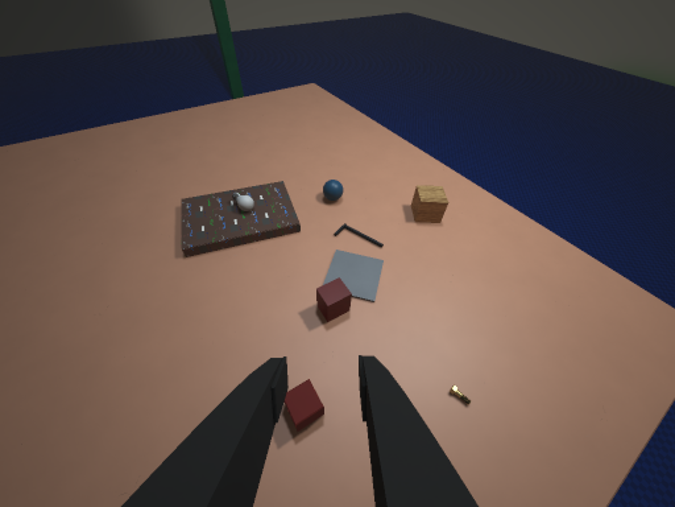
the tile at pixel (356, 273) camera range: 442 millimeters
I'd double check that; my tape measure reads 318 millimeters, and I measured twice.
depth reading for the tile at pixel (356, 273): 318 millimeters
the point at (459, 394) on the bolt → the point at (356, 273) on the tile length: 147 millimeters
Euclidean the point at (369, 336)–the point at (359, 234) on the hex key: 133 millimeters
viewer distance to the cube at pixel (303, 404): 212 millimeters
